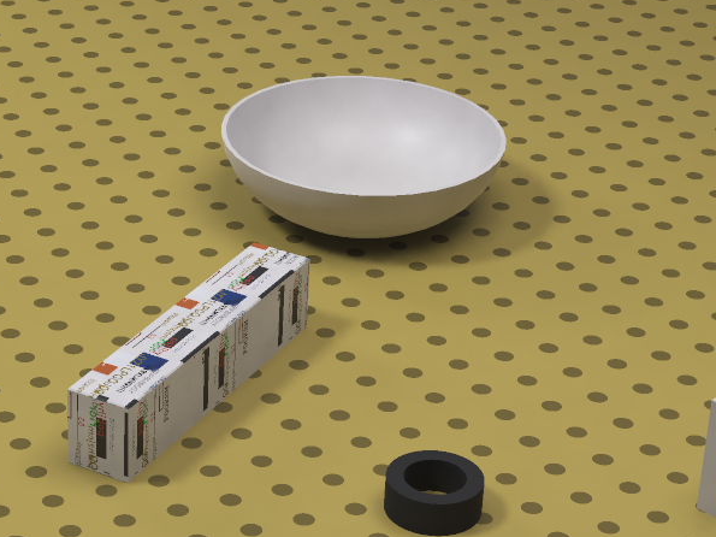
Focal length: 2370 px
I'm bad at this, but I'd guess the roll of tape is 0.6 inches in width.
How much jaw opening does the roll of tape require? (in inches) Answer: 1.9 inches
